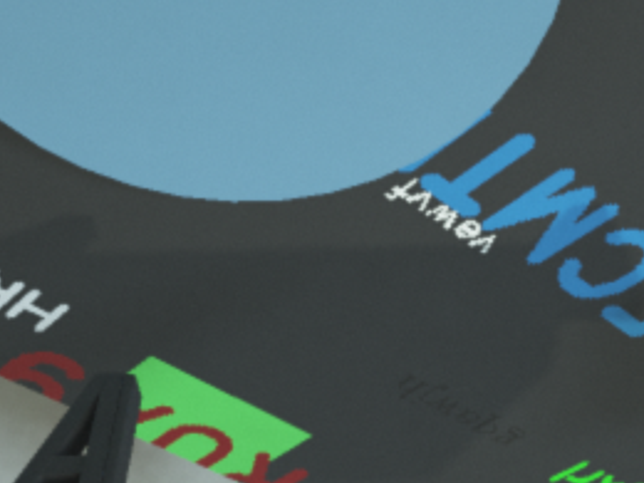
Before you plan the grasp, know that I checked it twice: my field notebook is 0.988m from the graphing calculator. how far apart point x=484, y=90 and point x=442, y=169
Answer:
approx. 0.022m
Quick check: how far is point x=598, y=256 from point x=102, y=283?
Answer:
approx. 0.094m
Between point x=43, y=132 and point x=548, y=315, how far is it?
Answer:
approx. 0.103m
